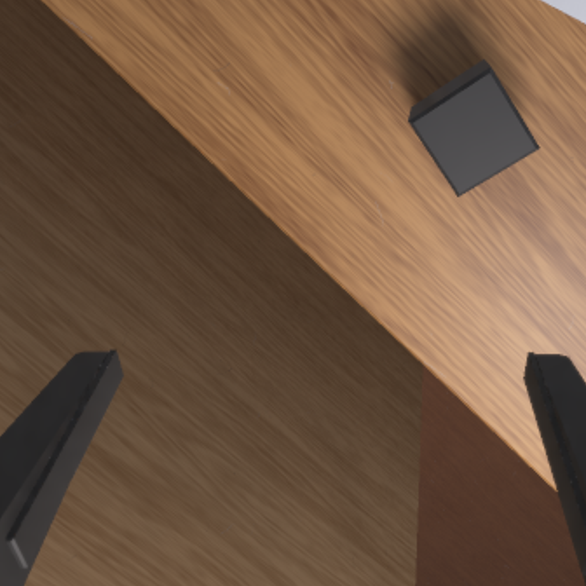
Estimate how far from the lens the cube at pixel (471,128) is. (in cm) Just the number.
18.4
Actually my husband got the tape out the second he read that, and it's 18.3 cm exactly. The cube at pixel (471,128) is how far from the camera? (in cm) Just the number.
18.3
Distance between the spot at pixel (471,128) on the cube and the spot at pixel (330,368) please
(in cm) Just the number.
34.5
